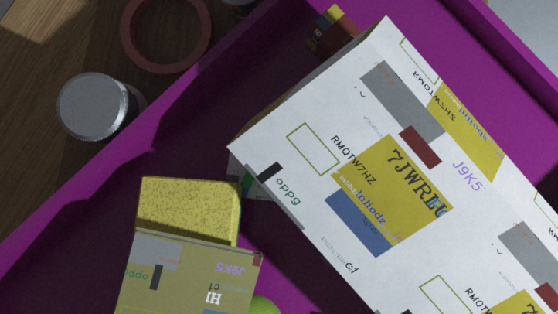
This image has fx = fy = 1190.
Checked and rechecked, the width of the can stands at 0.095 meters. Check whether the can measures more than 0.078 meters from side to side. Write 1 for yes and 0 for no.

1

